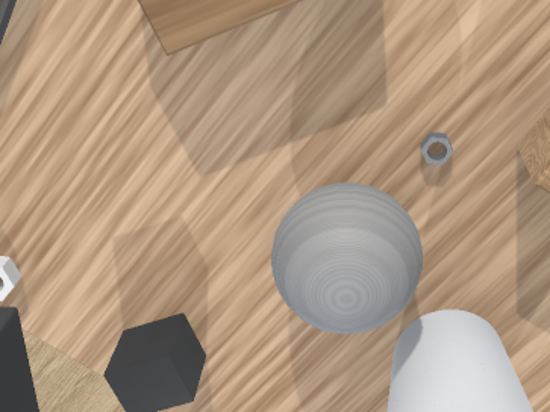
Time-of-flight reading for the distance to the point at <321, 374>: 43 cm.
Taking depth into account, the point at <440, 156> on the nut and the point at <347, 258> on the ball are 7 cm apart.
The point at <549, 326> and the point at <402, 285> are 12 cm apart.
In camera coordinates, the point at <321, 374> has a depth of 43 cm.
